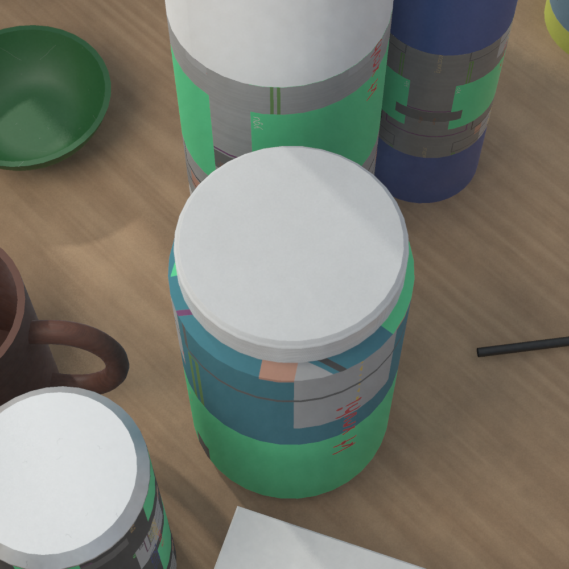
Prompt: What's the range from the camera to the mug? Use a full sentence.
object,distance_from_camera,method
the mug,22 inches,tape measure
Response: The depth of the mug is 22 inches.

